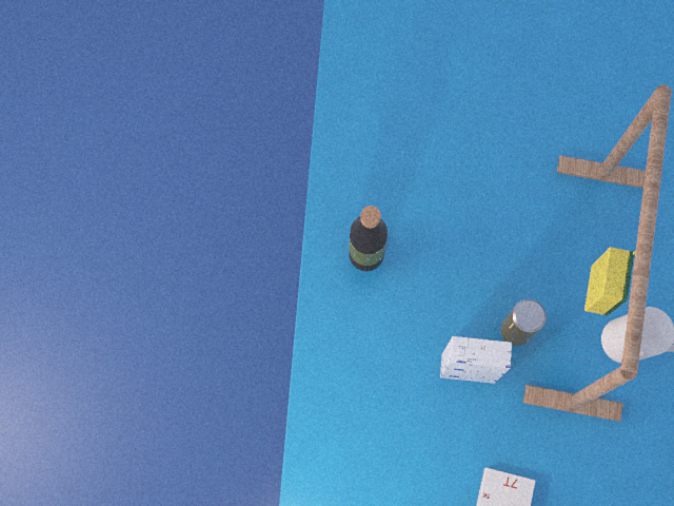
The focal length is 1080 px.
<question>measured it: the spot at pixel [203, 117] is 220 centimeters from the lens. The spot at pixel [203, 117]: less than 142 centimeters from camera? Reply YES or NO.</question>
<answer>NO</answer>
